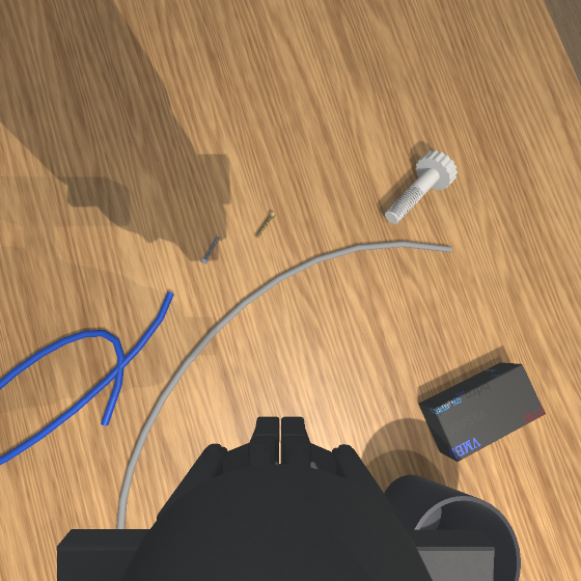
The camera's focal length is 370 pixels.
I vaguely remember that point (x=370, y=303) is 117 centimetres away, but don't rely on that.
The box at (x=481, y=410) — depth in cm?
32 centimetres
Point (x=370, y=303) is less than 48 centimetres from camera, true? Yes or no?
Yes
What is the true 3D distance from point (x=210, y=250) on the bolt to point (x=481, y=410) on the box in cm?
28 centimetres
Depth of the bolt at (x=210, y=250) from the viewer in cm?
33 centimetres
